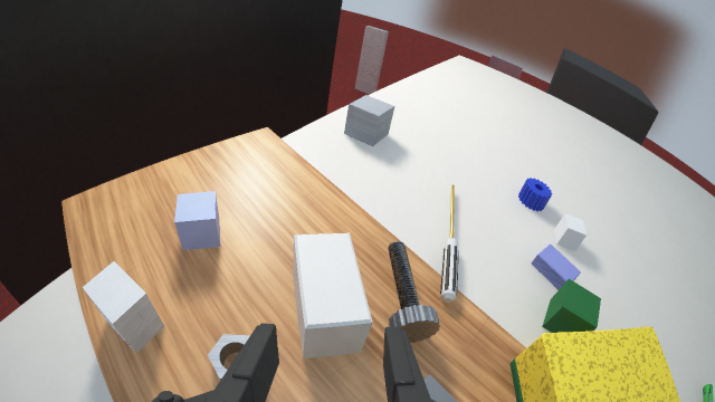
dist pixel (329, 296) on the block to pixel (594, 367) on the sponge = 15.6 centimeters
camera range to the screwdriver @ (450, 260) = 23.6 centimeters
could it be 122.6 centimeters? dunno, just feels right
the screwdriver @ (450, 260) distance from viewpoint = 23.6 centimeters
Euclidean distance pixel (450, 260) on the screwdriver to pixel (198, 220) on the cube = 17.3 centimeters
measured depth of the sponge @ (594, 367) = 14.7 centimeters
